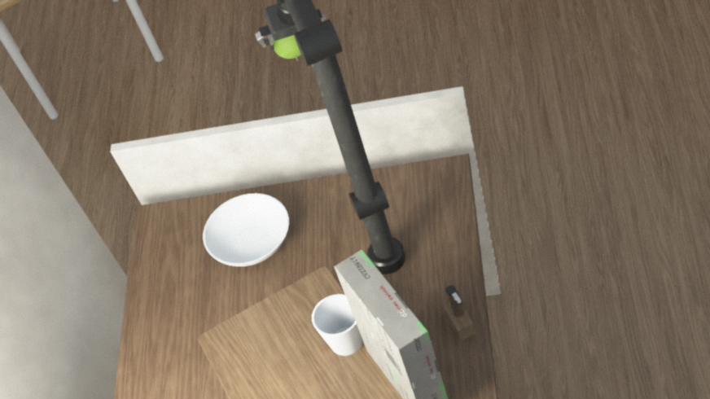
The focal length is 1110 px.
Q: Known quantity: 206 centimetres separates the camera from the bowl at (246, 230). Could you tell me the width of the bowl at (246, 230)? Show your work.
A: Distance from the camera = 206.0 cm, as given
Edges: (204, 230), (287, 230)
Size in pixels = 287 - 204 = 83 px
True size = distance from the camera × size in pixels / focal length = 206.0 × 83 / 1110 = 15.4 cm
